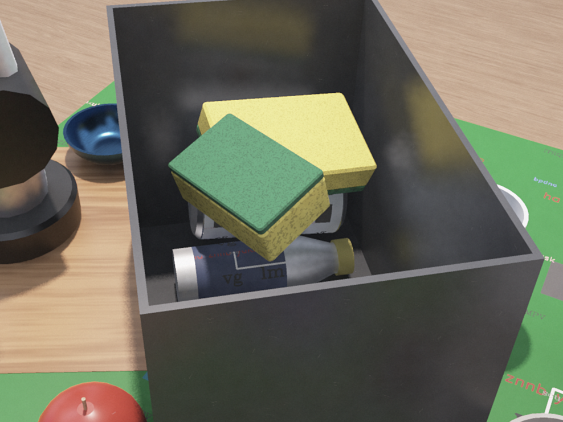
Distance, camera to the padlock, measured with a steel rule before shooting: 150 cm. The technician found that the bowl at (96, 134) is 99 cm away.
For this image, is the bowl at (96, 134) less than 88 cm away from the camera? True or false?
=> False
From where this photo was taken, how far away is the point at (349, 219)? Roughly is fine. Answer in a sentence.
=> The distance between the lens and the point at (349, 219) is 89 cm.
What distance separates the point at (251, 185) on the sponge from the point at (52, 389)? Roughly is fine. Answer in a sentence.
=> Taking depth into account, the point at (251, 185) on the sponge and the point at (52, 389) are 29 cm apart.
